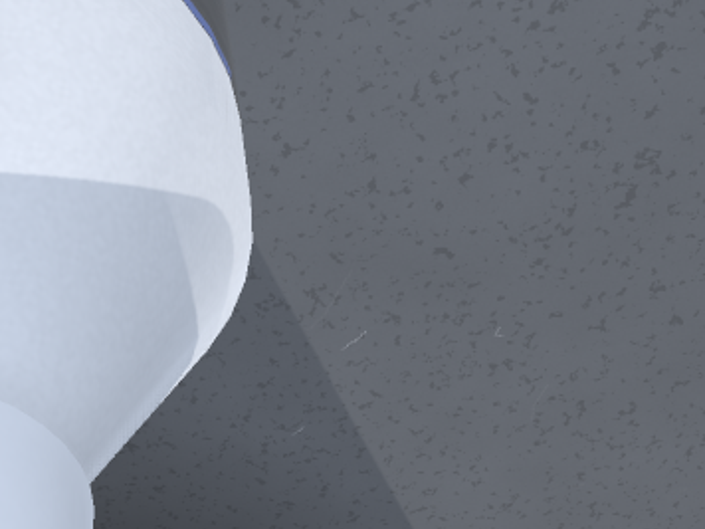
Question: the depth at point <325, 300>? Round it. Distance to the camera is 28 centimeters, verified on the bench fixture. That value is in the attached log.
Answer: 28 centimeters.

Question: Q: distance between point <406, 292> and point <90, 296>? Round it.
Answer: Roughly 19 centimeters.

